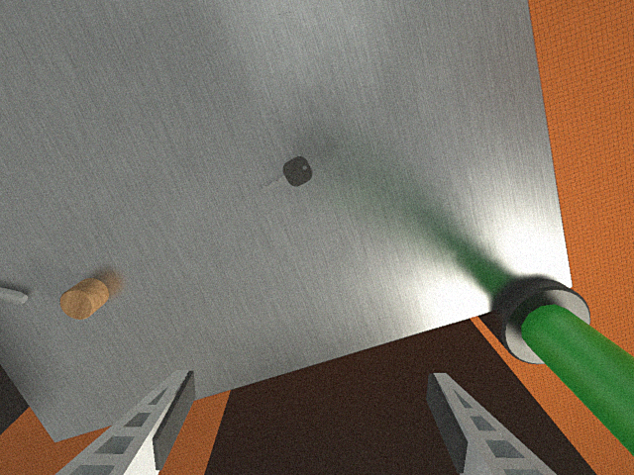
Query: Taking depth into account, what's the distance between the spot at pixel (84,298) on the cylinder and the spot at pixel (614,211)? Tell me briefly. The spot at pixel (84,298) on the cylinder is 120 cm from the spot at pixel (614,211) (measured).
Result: Straight line: 120 cm.
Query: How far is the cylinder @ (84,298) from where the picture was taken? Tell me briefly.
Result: The depth is 33.8 cm.
